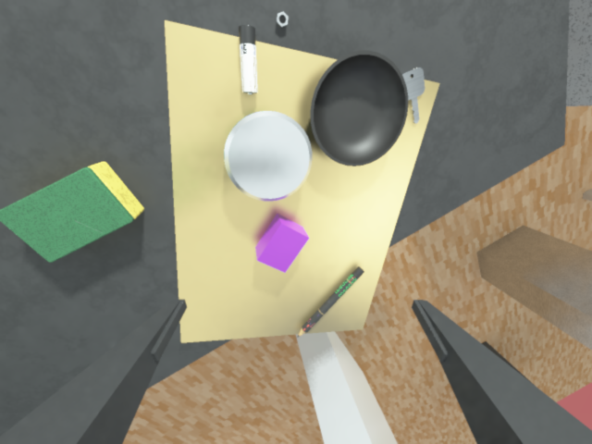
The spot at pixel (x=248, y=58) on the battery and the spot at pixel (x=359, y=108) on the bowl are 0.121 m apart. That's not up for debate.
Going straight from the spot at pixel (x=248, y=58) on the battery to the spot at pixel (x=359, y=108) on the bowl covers 0.121 m.
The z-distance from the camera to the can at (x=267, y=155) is 0.226 m.
